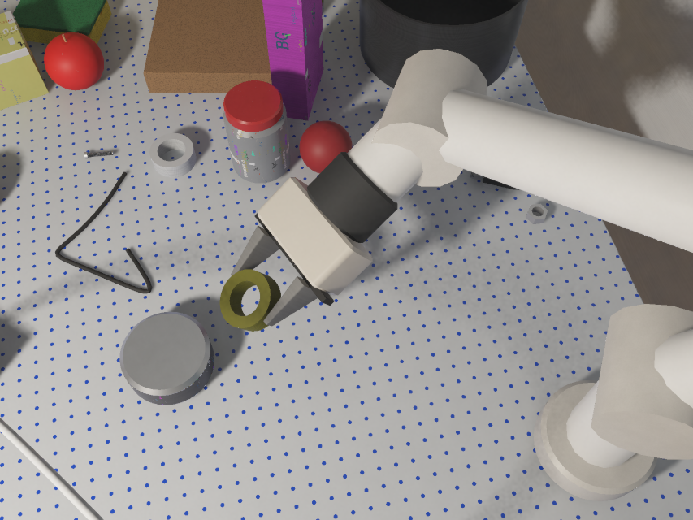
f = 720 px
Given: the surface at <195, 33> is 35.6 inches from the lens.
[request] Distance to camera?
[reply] The answer is 35.6 inches.
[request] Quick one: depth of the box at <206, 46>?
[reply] 35.1 inches from the camera.
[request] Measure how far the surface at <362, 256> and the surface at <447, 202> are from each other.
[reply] Straight line: 9.1 inches.
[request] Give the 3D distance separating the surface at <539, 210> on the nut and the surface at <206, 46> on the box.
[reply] Straight line: 17.8 inches.
